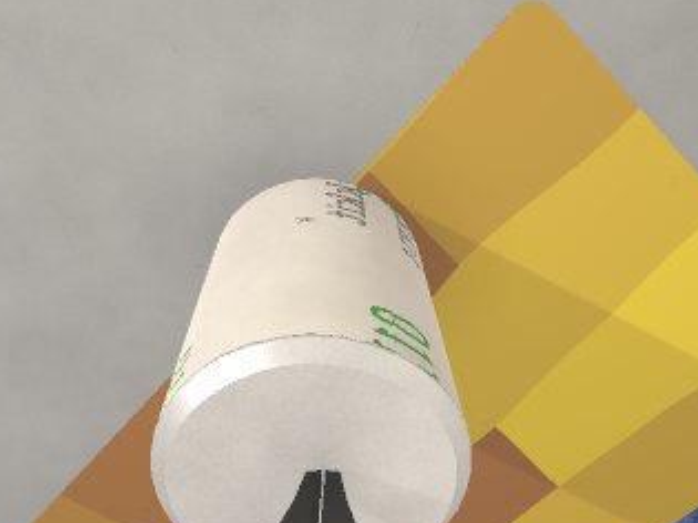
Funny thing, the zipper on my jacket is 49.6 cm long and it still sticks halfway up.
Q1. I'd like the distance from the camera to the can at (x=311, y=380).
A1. The can at (x=311, y=380) is at a depth of 14.6 cm.

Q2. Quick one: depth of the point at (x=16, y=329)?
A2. The camera depth at the point at (x=16, y=329) is 26.5 cm.

